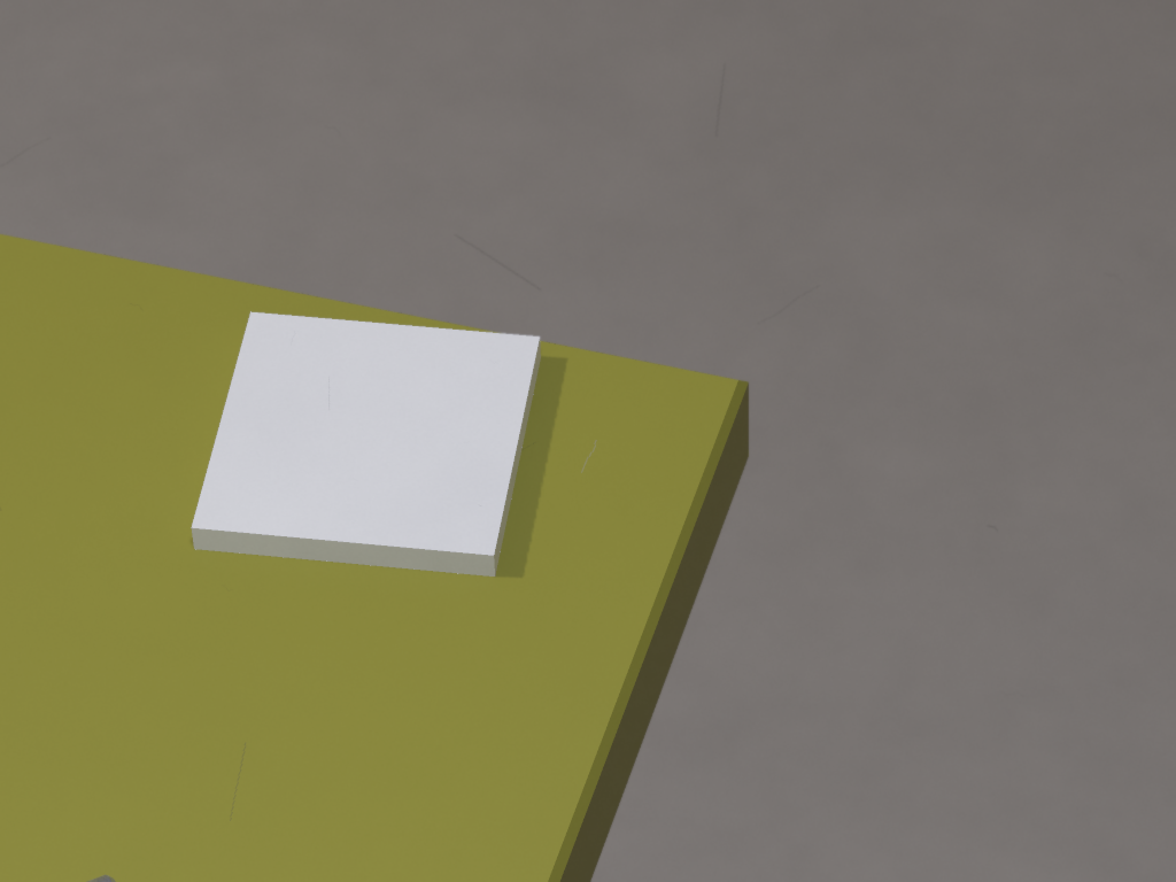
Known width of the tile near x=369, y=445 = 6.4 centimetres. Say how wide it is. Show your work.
Actual size = 6.4 cm, as given
No estimate is needed, so the answer is 6.4 cm.
